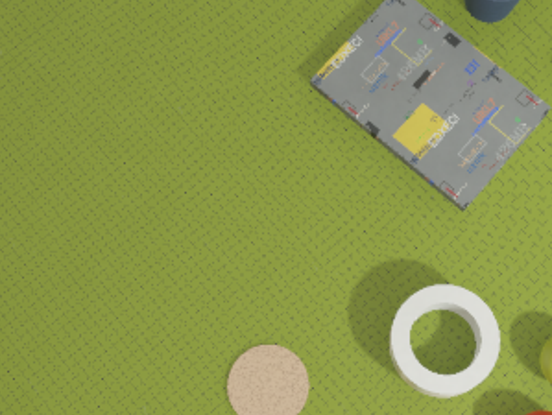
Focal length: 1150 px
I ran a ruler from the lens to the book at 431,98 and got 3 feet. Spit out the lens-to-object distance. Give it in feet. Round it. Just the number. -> 3
